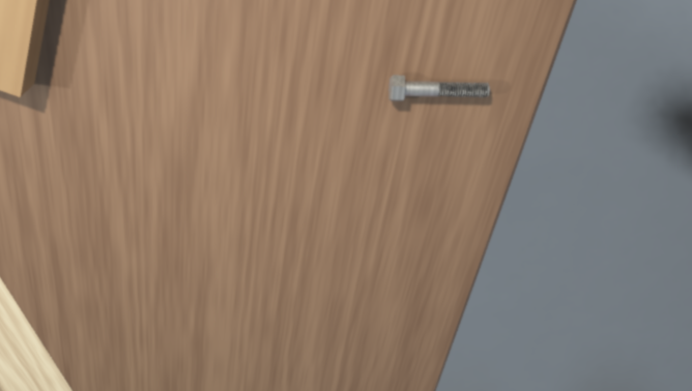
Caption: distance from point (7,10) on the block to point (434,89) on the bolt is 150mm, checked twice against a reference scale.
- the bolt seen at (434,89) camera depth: 218mm
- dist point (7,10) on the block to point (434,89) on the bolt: 150mm
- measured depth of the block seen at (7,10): 190mm
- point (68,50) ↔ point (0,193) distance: 77mm
